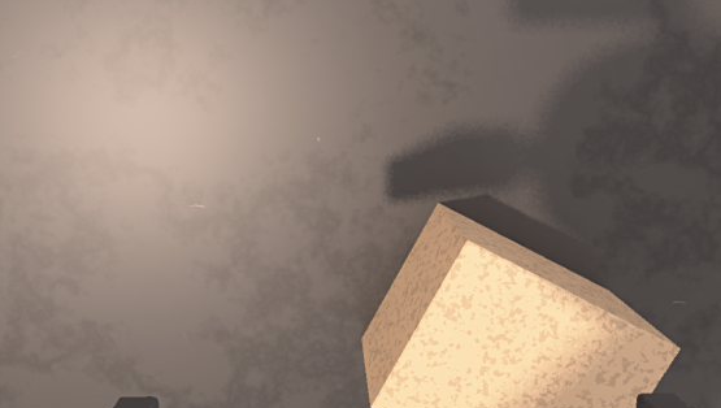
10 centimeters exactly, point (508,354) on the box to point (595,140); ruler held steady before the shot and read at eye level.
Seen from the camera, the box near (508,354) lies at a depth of 22.2 centimeters.
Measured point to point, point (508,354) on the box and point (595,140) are 10 centimeters apart.
